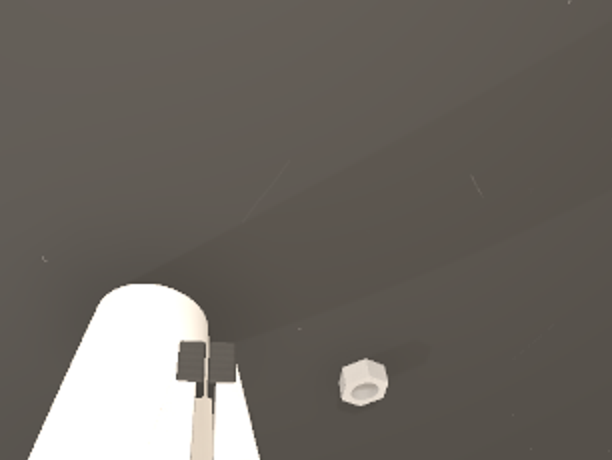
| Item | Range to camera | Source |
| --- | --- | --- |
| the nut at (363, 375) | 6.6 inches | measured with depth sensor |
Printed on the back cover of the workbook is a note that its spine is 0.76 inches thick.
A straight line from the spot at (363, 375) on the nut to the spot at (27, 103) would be 5.3 inches long.
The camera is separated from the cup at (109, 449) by 3.6 inches.
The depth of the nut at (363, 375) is 6.6 inches.
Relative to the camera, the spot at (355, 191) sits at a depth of 5.2 inches.
